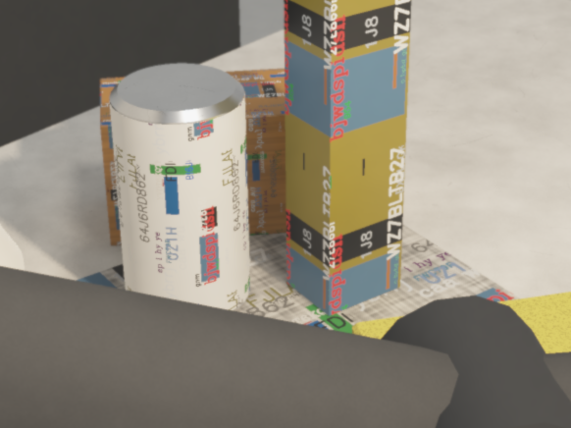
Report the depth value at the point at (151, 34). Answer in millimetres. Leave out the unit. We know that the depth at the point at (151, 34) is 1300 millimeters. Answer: 1300
